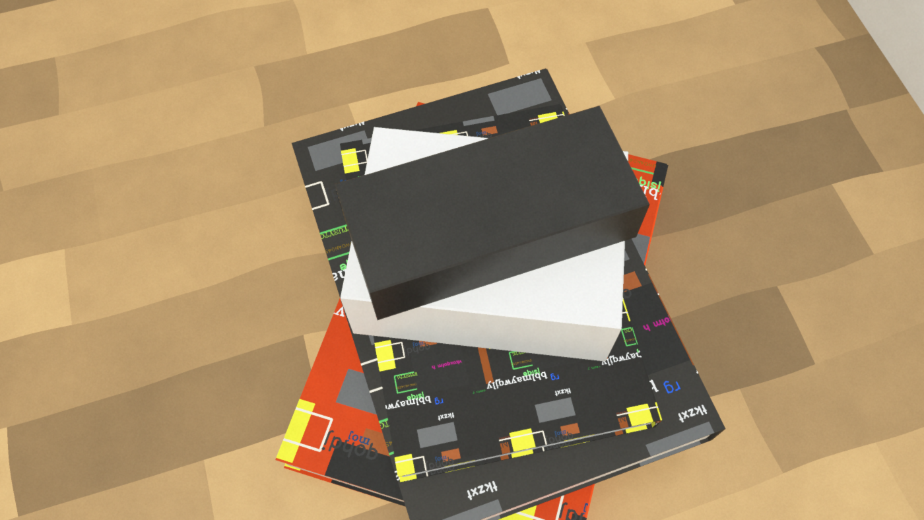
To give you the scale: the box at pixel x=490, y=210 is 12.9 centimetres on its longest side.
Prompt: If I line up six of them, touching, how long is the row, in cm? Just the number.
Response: 77.4

